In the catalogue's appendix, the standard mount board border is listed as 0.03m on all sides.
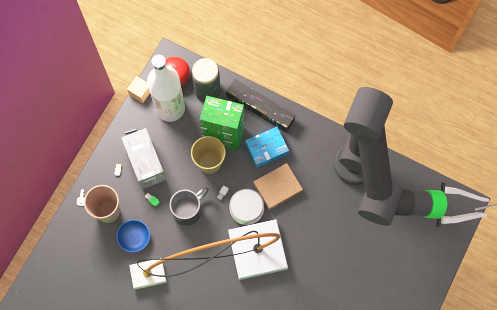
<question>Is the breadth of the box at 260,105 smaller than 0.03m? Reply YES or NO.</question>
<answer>NO</answer>
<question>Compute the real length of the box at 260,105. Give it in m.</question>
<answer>close to 0.19m</answer>
